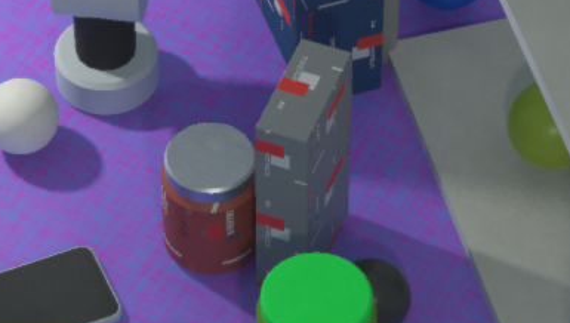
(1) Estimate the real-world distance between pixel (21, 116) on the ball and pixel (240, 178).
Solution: 0.2 metres
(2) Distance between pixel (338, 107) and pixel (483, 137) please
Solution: 0.2 metres
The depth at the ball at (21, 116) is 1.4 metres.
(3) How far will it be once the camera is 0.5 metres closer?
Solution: 0.9 metres
